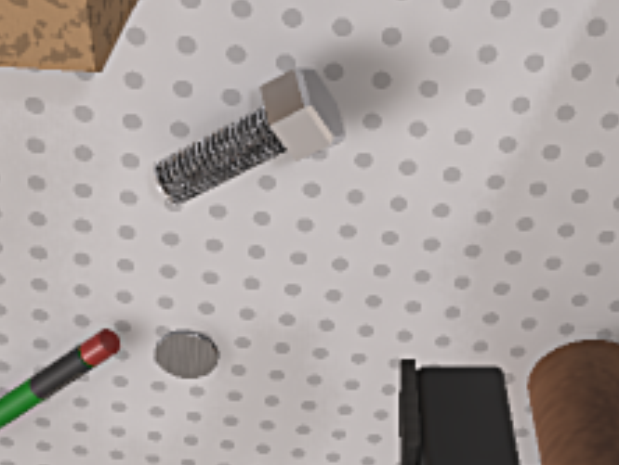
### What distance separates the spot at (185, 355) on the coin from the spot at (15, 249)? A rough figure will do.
About 2 inches.

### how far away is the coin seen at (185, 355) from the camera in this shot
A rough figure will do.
About 11 inches.

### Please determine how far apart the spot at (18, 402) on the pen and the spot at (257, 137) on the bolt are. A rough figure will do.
About 5 inches.

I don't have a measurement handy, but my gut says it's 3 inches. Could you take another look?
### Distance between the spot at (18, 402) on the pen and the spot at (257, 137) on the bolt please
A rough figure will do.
About 5 inches.

